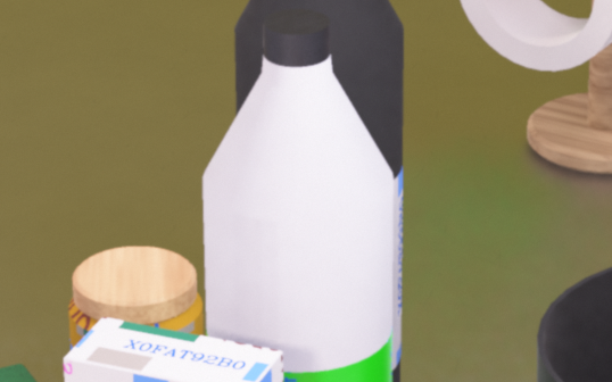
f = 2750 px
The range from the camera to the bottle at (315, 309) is 1.25 m.
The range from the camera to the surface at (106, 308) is 1.45 m.
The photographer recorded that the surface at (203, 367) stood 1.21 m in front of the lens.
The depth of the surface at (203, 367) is 1.21 m.
